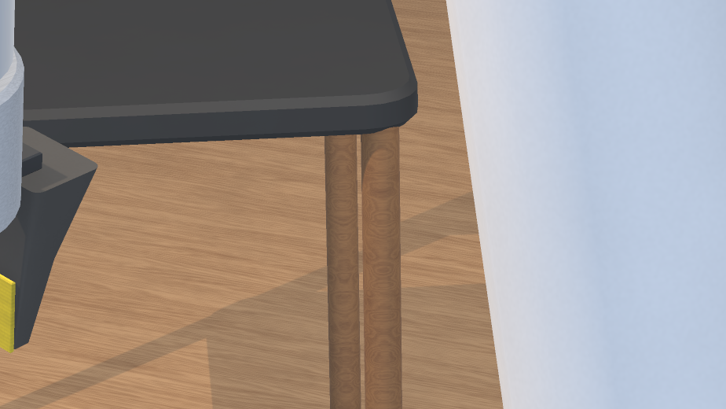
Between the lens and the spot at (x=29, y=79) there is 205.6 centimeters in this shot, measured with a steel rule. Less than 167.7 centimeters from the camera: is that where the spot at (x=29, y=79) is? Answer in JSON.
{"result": false}

